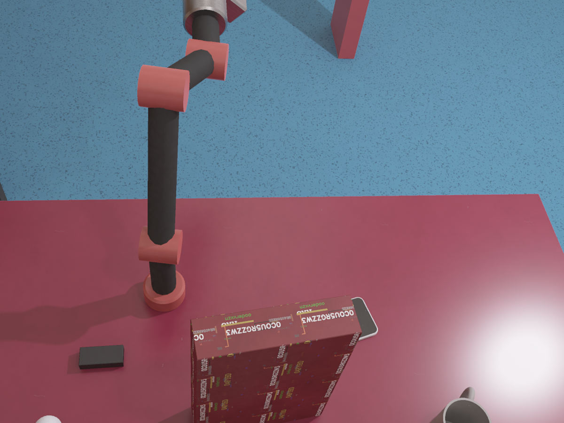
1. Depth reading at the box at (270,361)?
Approx. 74.6 cm.
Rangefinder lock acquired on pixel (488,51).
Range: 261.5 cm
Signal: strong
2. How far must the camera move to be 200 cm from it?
61.5 cm.
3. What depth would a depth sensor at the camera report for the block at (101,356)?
Approx. 97.5 cm.
